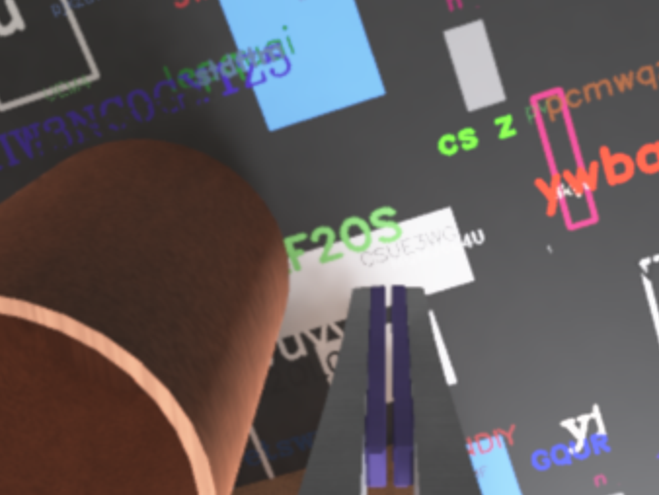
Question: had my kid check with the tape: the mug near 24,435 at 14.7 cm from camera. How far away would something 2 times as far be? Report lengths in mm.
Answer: 294 mm

